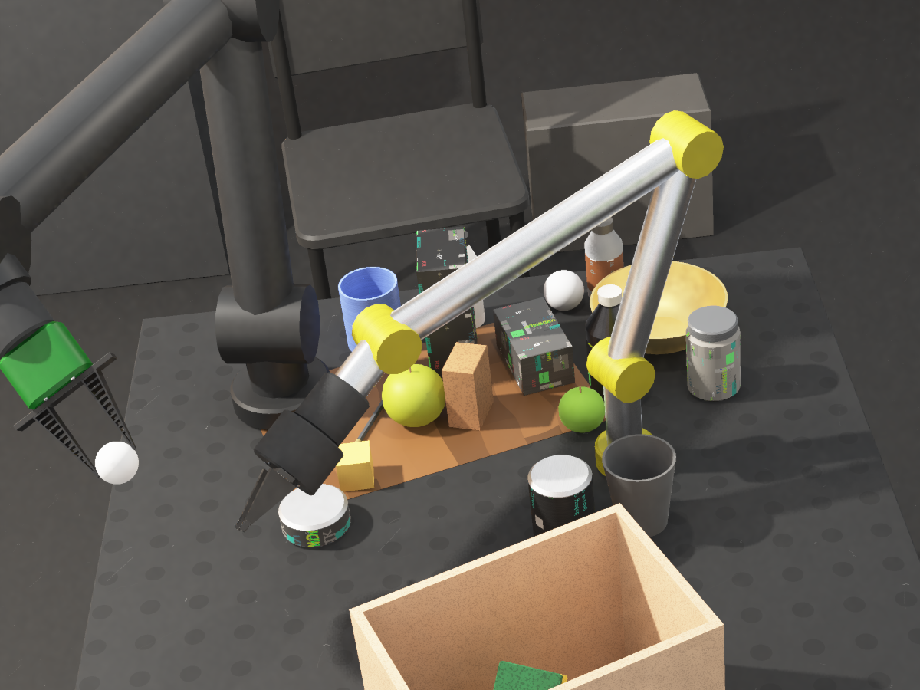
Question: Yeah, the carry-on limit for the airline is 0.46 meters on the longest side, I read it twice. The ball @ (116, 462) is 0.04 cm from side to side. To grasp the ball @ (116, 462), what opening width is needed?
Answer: It looks closer to 0.04 meters, so I'd double-check that 0.04 cm.

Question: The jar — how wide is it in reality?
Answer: 0.07 meters.

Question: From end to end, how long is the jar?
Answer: 0.12 meters.

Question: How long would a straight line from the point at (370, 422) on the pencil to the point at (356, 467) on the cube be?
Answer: 0.13 meters.

